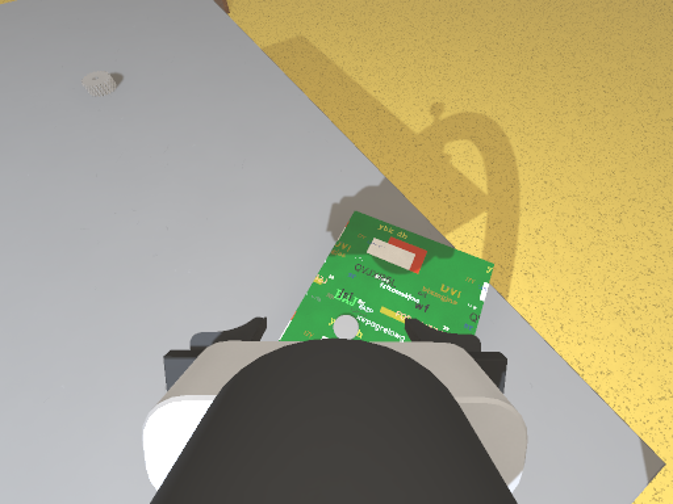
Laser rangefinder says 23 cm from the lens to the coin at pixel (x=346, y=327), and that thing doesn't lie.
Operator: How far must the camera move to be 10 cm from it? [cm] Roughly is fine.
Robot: 13
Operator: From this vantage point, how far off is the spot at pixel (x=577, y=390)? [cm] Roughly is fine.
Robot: 23
